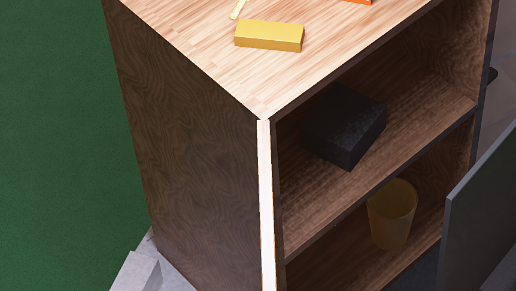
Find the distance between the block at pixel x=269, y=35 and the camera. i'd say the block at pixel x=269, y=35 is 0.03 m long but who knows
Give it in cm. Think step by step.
Actual size ≈ 8.0 cm
Endpoints: (234, 32), (303, 39)
Apparent size = √((303 - 234)² + (39 - 32)²) = 69 px
Focal length ≈ 1110 px
Distance = focal length · actual size / apparent size = 1110 · 8.0 / 69 = 128.7 cm
